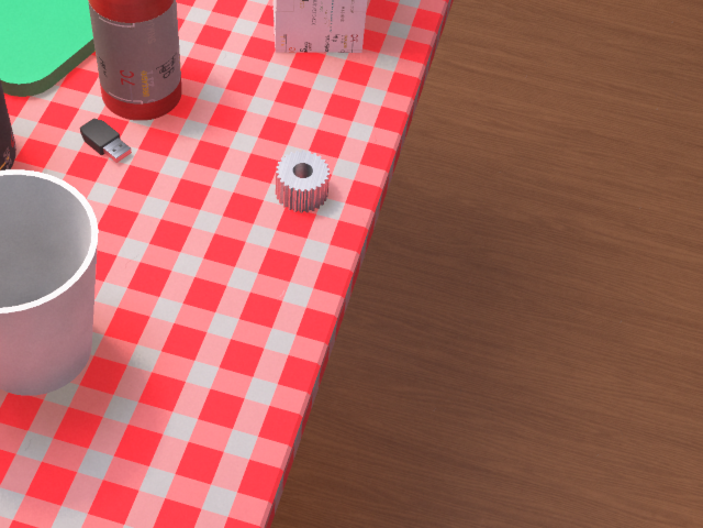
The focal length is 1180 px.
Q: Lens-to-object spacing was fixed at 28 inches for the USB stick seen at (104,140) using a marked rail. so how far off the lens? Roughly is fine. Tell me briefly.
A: It's 28 inches, as stated.
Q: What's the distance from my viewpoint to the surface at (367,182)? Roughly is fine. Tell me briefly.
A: That's 28 inches.
